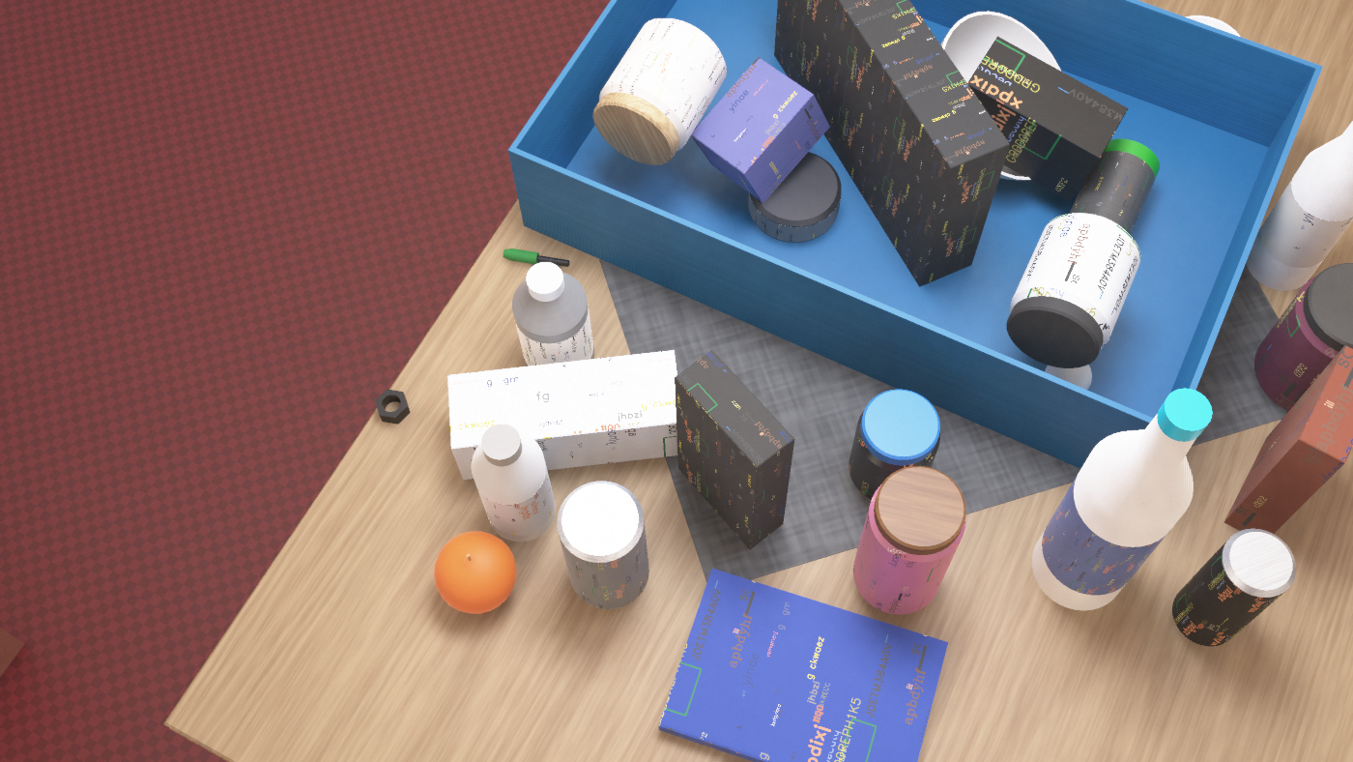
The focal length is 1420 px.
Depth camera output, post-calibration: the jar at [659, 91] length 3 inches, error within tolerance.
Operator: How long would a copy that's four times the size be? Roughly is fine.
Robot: 12 inches
